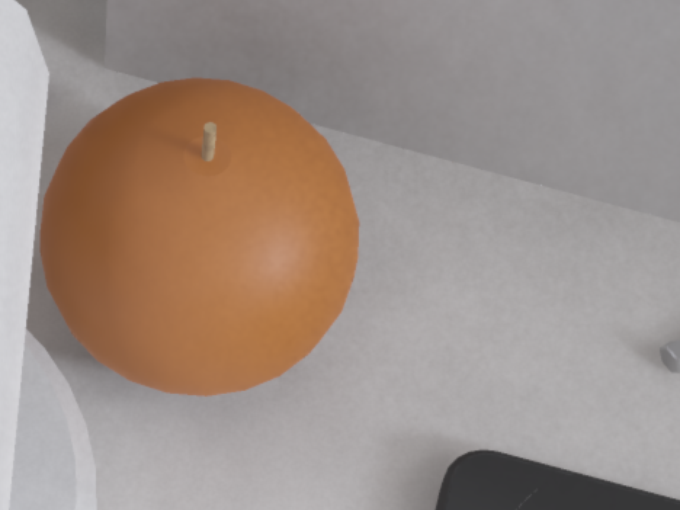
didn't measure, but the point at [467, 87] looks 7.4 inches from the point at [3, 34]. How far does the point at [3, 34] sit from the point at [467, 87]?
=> 6.3 inches
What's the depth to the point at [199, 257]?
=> 20.2 inches
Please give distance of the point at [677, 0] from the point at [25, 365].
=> 5.9 inches
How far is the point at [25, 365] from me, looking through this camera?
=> 20.5 inches
